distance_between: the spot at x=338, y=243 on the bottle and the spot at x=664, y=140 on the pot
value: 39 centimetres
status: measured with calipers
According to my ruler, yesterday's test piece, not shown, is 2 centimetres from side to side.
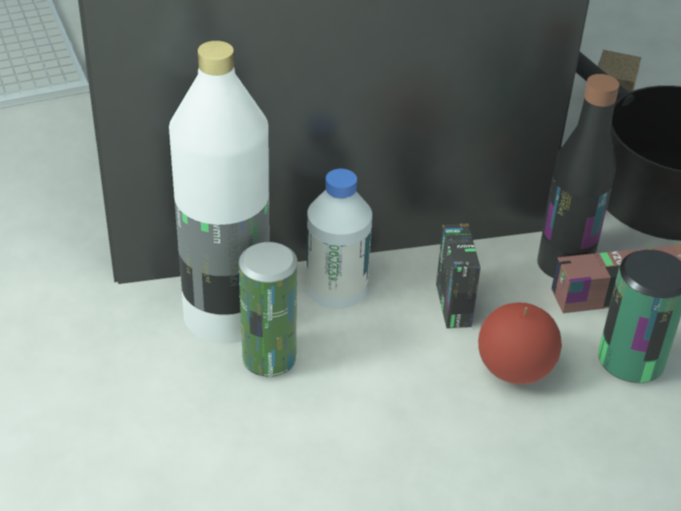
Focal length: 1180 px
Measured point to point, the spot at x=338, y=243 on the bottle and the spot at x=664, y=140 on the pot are 39 centimetres apart.
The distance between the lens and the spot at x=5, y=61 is 121 centimetres.
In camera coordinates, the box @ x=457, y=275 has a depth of 92 centimetres.
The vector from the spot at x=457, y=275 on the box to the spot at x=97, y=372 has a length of 29 centimetres.
